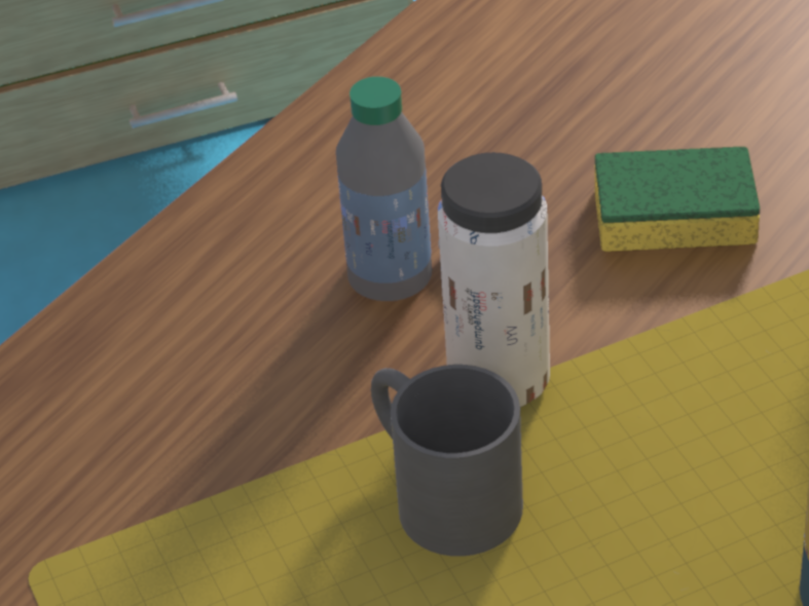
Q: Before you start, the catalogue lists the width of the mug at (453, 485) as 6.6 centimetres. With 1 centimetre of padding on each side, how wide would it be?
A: 8.6 centimetres.
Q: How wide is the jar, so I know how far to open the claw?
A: 5.8 centimetres.
